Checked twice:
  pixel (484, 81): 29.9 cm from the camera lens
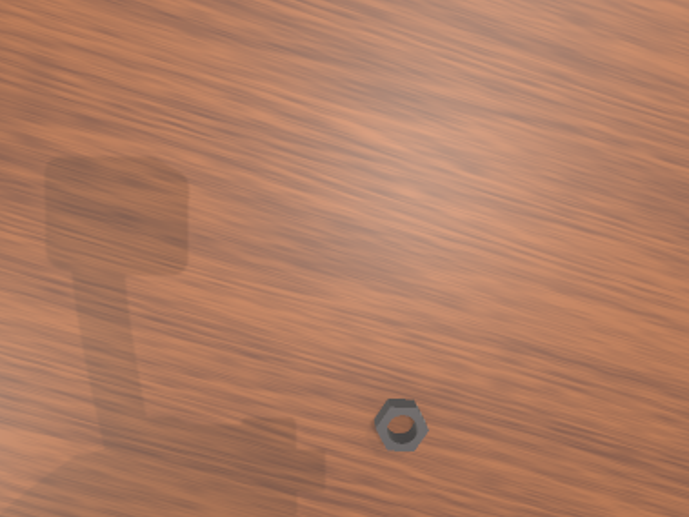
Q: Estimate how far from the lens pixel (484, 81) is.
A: 29.9 cm
